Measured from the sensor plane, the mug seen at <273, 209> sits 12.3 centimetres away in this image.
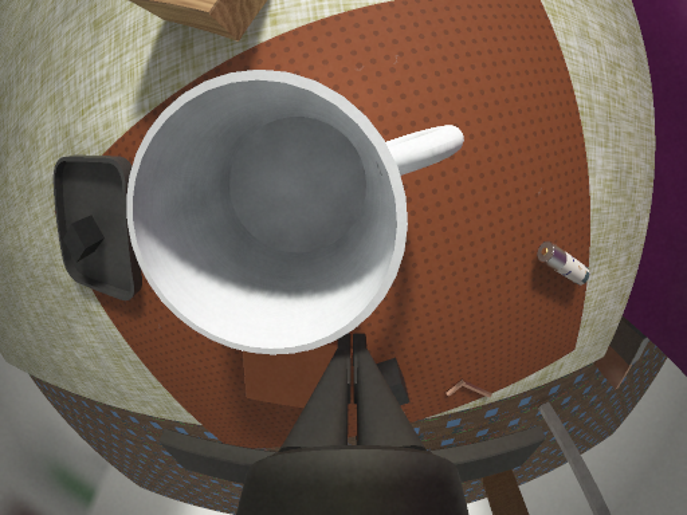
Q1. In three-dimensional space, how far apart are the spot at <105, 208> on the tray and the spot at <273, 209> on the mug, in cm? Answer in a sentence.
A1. Measured point to point, the spot at <105, 208> on the tray and the spot at <273, 209> on the mug are 11.3 centimetres apart.

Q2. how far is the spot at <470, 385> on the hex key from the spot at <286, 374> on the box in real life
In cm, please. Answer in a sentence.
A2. The distance from the spot at <286, 374> on the box to the spot at <470, 385> on the hex key is 13.5 centimetres.

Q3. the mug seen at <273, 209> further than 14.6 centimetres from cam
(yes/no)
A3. No.

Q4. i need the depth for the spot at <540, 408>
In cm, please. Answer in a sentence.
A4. The spot at <540, 408> sits 111.4 centimetres from the camera.

